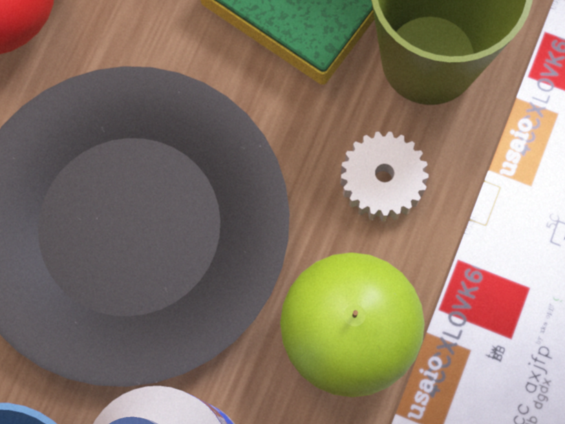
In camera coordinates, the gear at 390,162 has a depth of 56 cm.
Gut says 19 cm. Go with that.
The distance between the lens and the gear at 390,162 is 56 cm.
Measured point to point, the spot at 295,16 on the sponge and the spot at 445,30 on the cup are 9 cm apart.
